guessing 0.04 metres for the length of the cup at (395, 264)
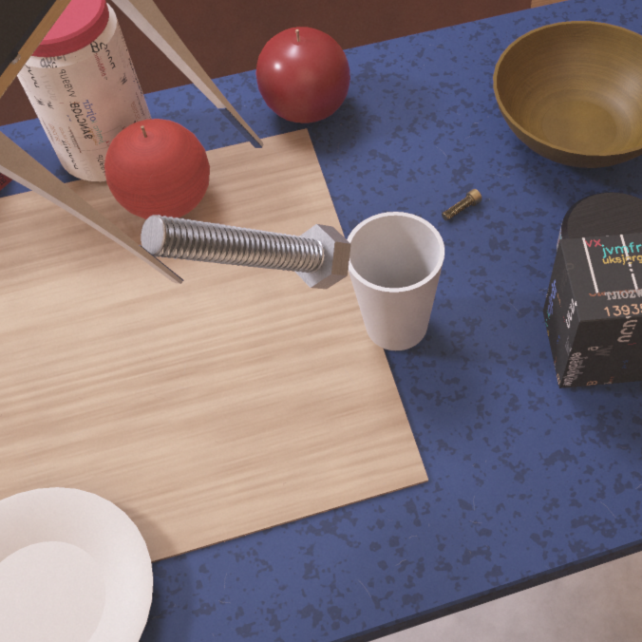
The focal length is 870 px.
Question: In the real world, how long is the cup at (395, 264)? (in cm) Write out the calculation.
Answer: Depth ≈ 62.0 cm
Endpoints: (396, 212), (396, 349)
Size in the image = 349 − 212 = 137 px
True size = depth × size in the image ÷ focal length = 62.0 × 137 ÷ 870 = 9.8 cm
